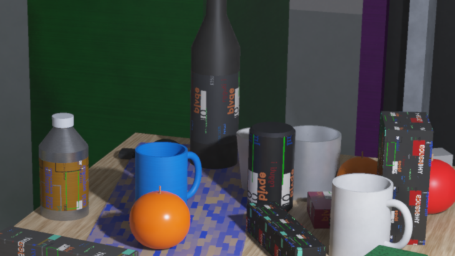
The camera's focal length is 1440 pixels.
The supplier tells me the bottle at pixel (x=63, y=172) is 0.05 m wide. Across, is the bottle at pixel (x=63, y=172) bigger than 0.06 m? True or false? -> false
